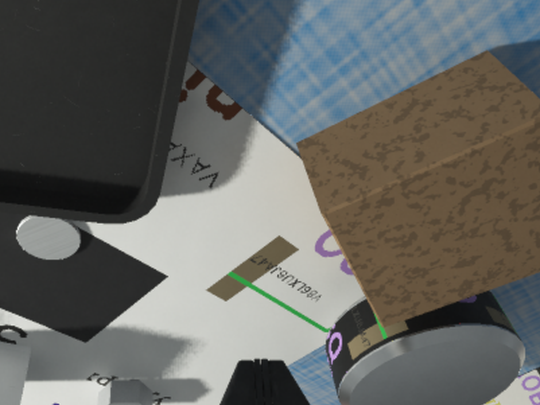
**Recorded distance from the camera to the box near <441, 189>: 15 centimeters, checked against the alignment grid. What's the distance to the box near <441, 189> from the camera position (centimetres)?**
15 centimeters

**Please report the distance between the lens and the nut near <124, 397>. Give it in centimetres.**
24.8 centimeters

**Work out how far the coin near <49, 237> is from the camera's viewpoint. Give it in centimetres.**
18.3 centimeters

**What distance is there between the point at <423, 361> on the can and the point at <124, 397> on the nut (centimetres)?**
14.7 centimeters

